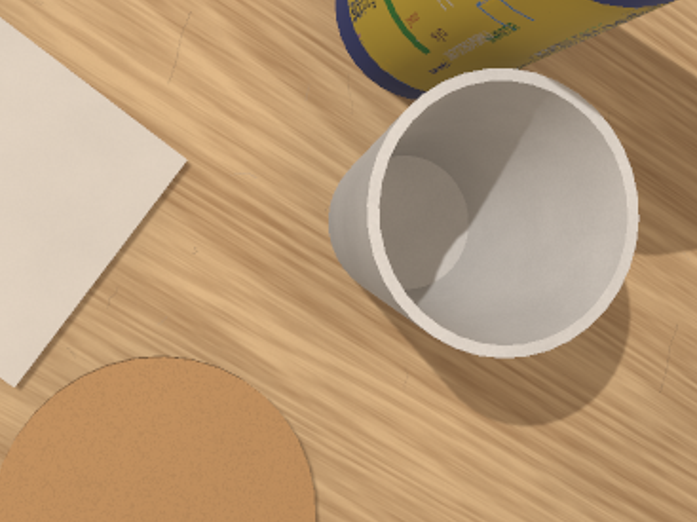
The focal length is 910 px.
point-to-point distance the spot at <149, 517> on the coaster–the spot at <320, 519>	54 mm
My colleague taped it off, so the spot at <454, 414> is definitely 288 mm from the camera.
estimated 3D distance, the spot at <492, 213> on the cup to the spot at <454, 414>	65 mm
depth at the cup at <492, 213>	272 mm
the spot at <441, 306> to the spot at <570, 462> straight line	81 mm
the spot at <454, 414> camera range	288 mm
